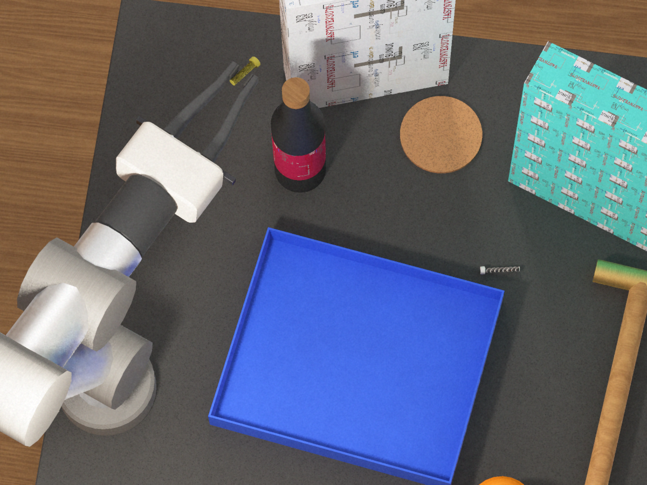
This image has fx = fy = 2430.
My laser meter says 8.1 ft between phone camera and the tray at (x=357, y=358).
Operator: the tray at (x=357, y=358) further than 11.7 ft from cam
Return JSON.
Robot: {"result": false}
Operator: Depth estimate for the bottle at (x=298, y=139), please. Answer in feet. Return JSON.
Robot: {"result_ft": 7.9}
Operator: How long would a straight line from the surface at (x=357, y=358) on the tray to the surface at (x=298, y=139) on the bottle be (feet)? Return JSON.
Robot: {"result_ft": 0.8}
